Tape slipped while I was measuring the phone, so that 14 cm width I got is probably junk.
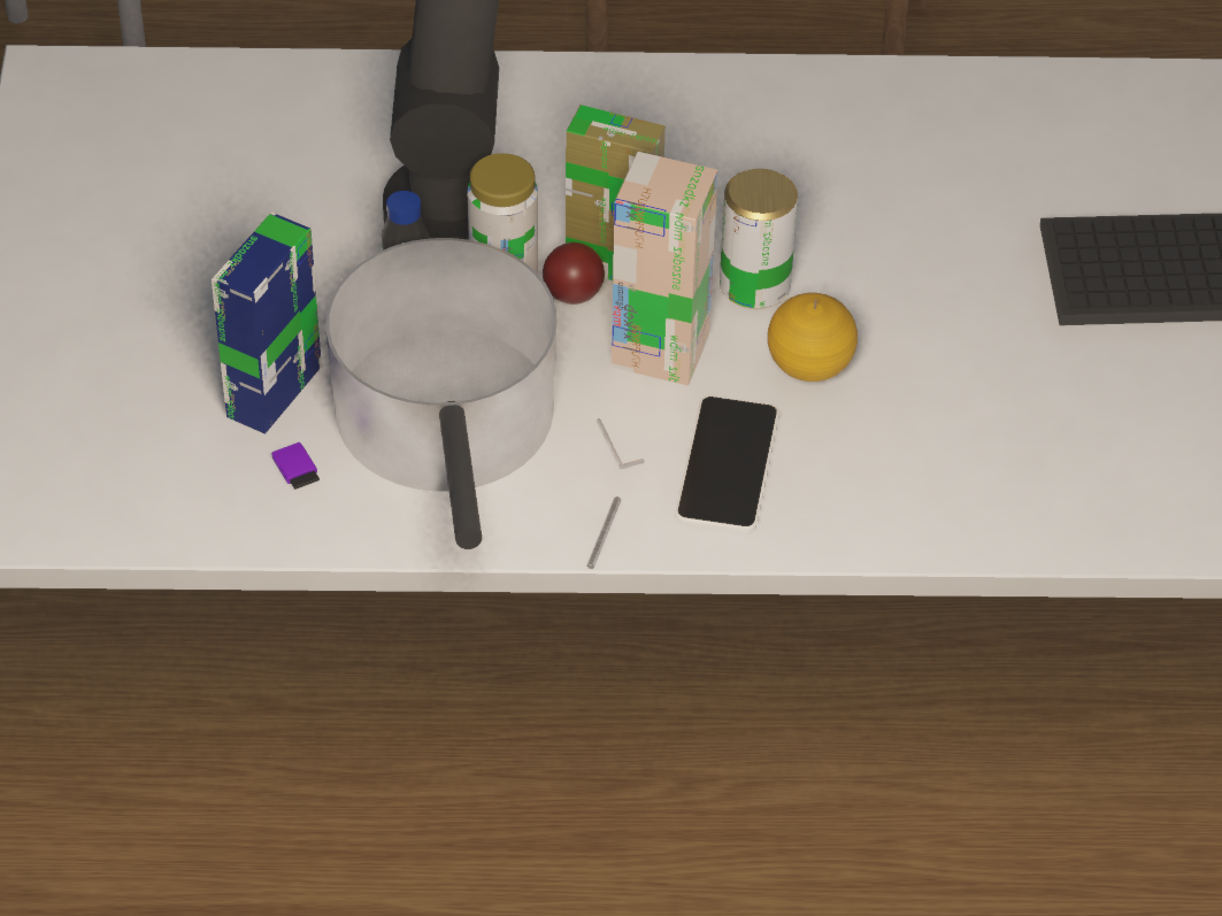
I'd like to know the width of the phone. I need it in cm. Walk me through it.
Depth ≈ 289.4 cm
Endpoints: (687, 456), (766, 472)
Size in the image = sqrt((766 - 687)^2 + (472 - 456)^2) = 81 px
Focal length ≈ 3300 px
Actual size = depth * size in the image / focal length = 289.4 * 81 / 3300 = 7.1 cm
